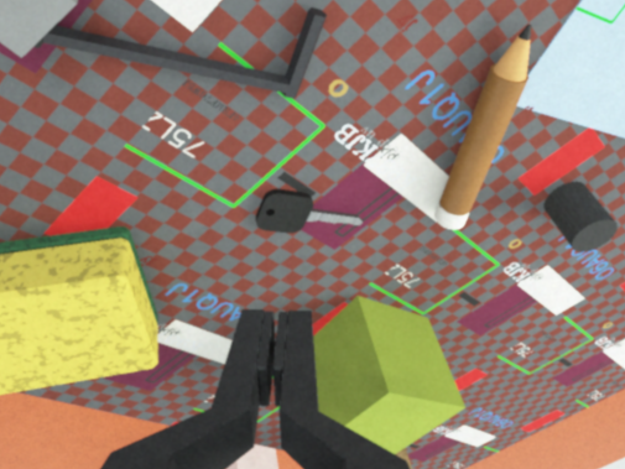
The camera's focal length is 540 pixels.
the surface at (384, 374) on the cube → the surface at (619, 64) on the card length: 173 mm
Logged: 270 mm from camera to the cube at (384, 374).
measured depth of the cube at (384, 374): 270 mm
